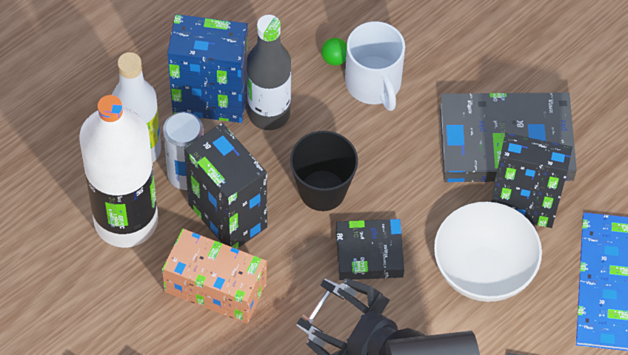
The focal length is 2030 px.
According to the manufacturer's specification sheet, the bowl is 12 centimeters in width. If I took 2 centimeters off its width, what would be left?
10 centimeters
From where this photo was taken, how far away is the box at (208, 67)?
231 centimeters
